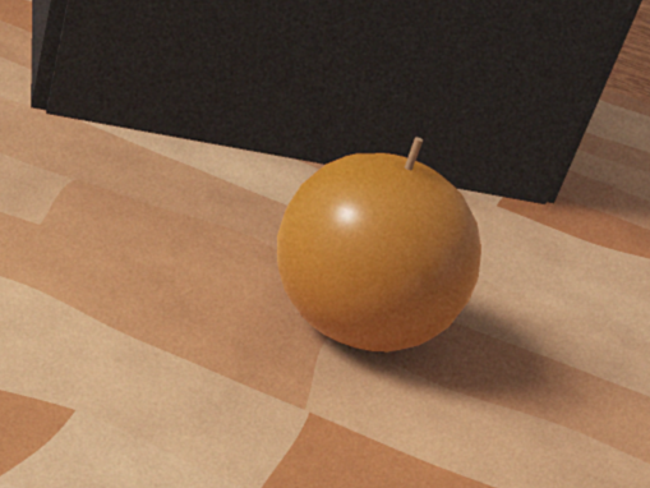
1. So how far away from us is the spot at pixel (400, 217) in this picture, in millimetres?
326 millimeters
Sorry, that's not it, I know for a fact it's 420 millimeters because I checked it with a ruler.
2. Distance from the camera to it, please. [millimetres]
420 millimeters
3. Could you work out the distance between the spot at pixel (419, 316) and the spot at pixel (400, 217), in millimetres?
40 millimeters
